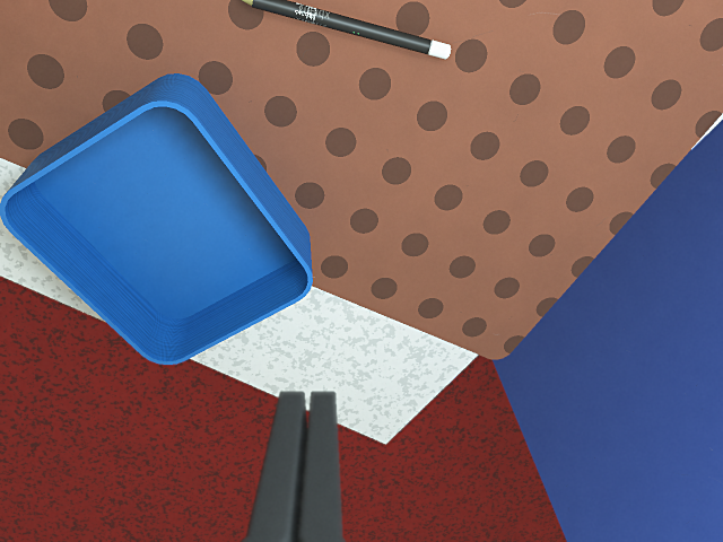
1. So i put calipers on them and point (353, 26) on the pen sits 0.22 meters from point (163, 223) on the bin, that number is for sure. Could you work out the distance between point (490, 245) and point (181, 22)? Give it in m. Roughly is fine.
0.31 meters
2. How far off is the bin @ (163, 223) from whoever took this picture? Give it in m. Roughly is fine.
0.51 meters
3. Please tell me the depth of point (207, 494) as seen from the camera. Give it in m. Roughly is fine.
2.05 meters
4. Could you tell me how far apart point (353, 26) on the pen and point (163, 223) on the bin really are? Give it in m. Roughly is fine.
0.22 meters
